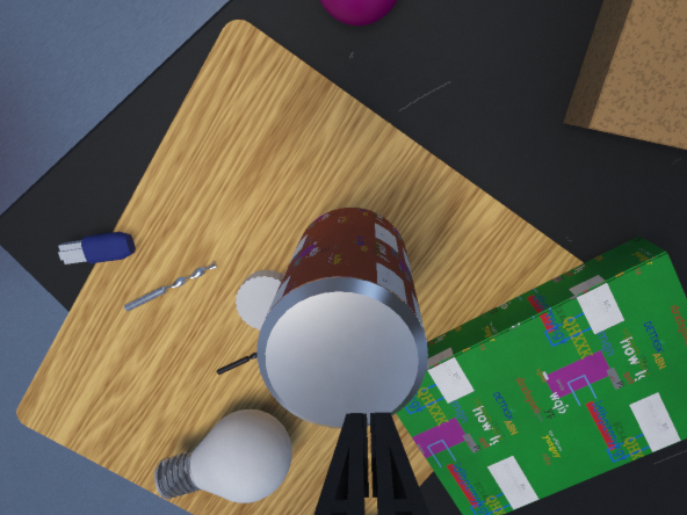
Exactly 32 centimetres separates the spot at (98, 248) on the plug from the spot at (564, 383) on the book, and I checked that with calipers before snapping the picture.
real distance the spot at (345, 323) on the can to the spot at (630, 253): 21 centimetres
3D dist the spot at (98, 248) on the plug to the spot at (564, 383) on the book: 32 centimetres
